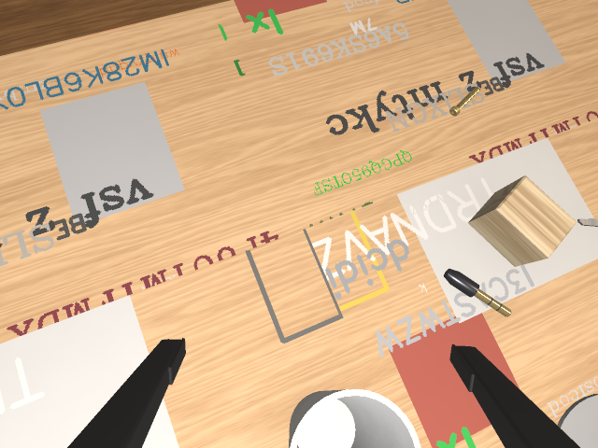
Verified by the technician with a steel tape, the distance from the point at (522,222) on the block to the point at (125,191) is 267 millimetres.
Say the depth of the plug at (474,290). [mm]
Approximately 290 mm.
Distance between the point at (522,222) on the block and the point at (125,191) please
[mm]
267 mm.
